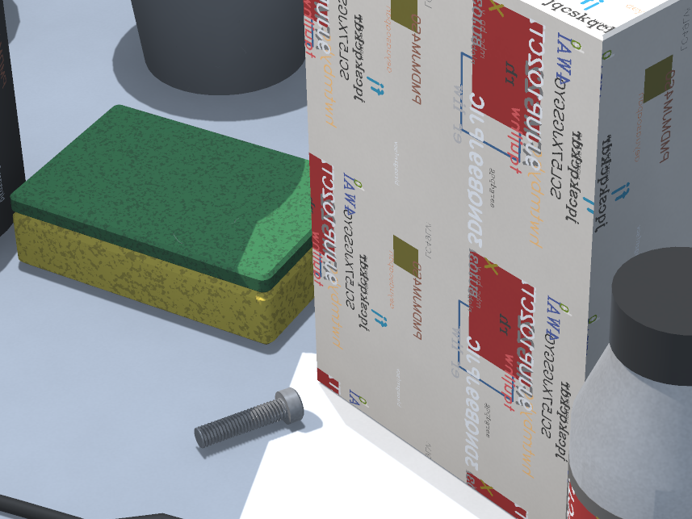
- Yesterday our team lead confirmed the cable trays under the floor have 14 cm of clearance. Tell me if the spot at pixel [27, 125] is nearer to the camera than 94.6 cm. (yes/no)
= Yes
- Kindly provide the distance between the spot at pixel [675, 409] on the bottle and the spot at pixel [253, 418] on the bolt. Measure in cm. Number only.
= 16.5
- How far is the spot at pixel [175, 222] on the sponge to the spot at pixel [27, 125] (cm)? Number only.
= 10.9
